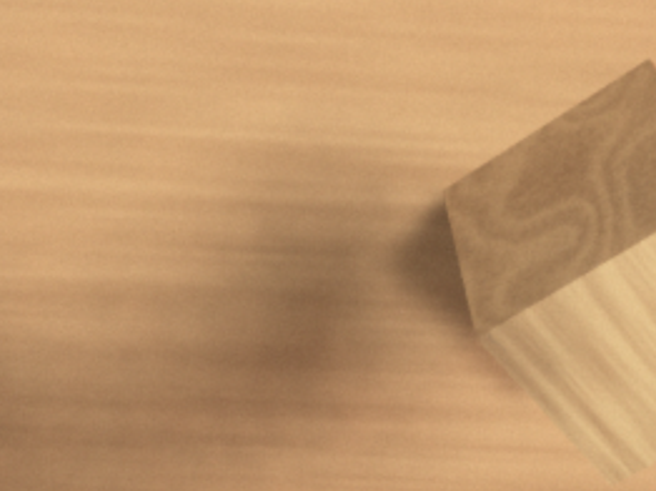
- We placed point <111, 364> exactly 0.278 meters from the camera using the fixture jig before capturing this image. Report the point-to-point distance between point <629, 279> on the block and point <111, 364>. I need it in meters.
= 0.098
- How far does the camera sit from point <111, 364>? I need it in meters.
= 0.278
